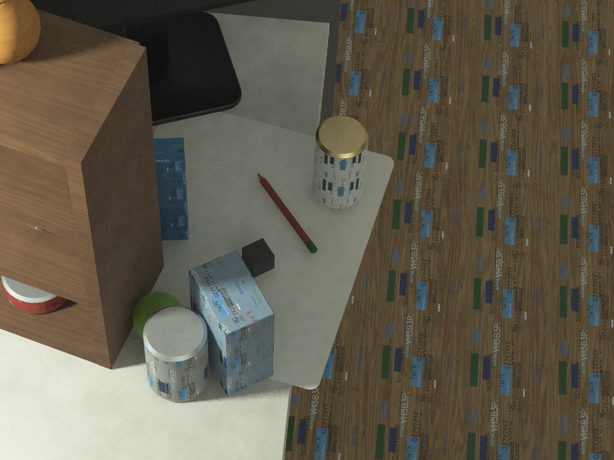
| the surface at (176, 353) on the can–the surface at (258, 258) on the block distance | 0.7 ft. |
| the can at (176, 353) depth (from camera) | 6.3 ft. |
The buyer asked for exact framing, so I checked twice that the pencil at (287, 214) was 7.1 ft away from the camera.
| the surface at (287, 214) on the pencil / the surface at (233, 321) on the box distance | 0.9 ft. |
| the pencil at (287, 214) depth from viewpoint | 7.1 ft. |
